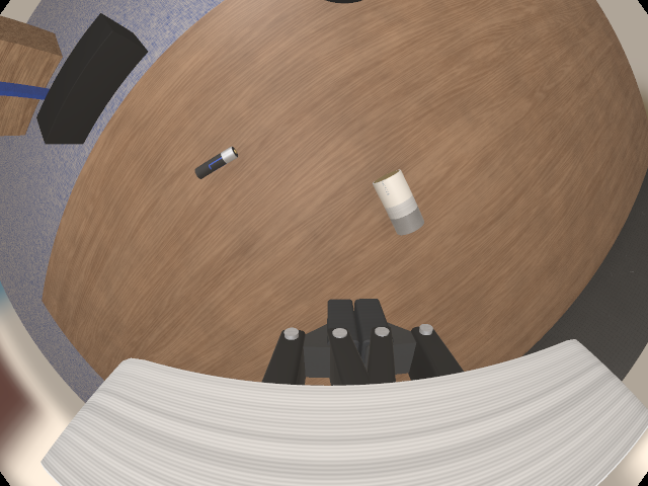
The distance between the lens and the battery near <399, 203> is 23.2cm.
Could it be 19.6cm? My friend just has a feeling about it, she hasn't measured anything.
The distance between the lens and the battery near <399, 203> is 23.2cm.
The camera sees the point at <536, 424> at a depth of 2cm.
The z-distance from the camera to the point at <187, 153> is 24.3cm.
